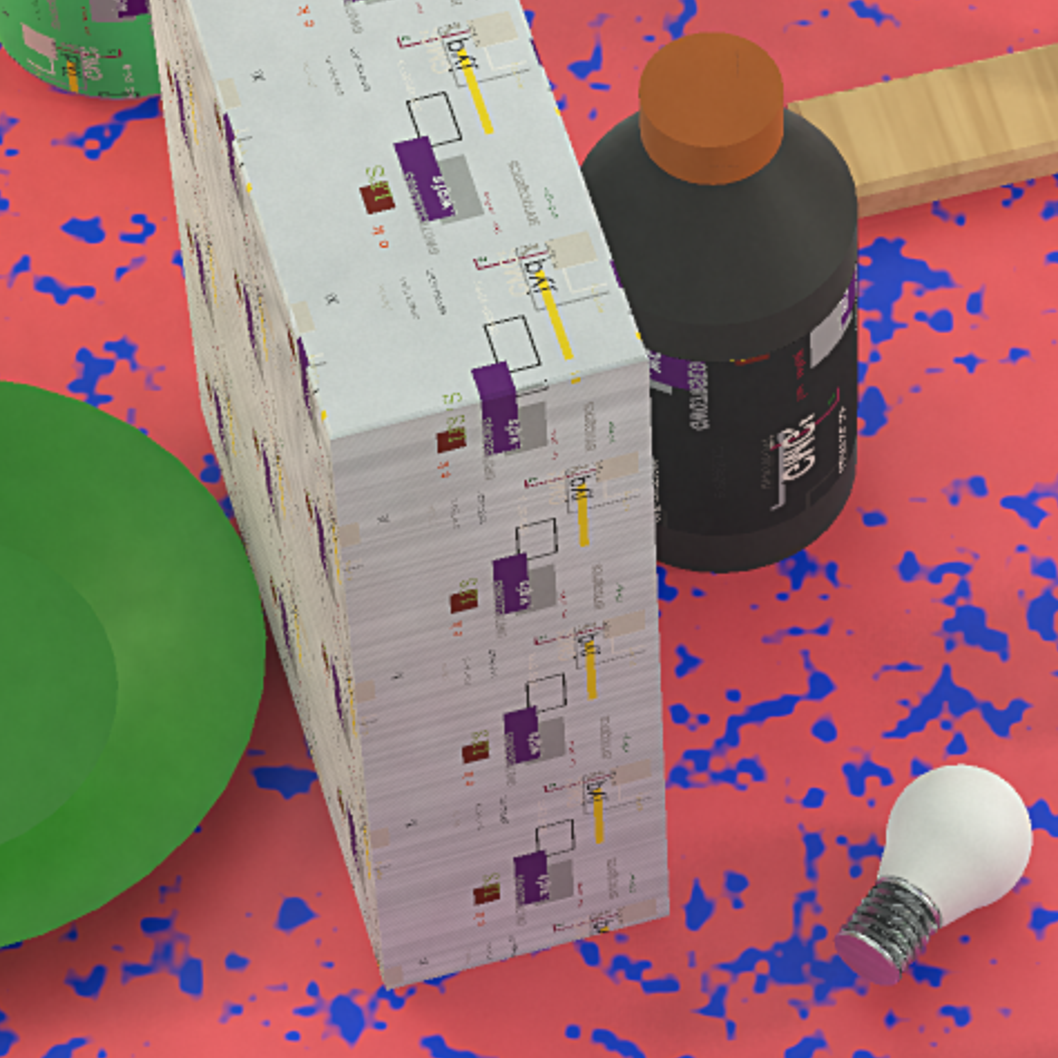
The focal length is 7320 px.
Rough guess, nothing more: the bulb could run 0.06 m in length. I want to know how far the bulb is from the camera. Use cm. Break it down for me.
True size ≈ 4.9 cm
Opposite edges: (835, 939), (1014, 792)
Size in the image = sqrt((1014 - 835)^2 + (939 - 792)^2) = 232 px
Distance = focal length * true size / size in the image = 7320 * 4.9 / 232 = 154.6 cm
